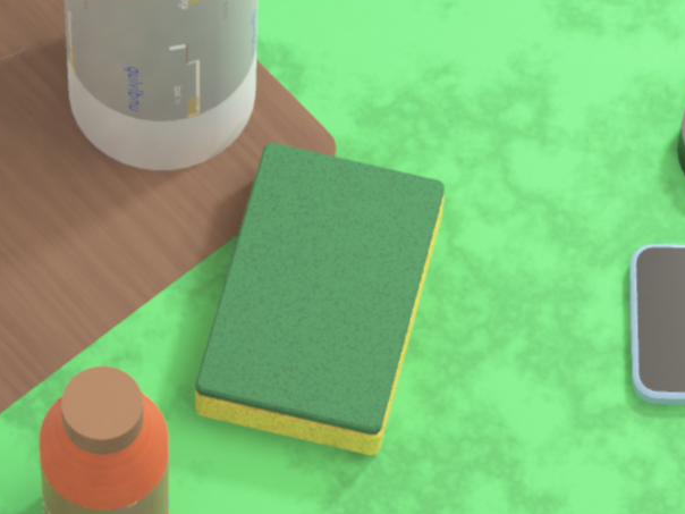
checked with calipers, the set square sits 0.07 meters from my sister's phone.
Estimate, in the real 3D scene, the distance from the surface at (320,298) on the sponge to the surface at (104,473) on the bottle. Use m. 0.14 meters
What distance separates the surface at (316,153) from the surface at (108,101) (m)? 0.09 meters
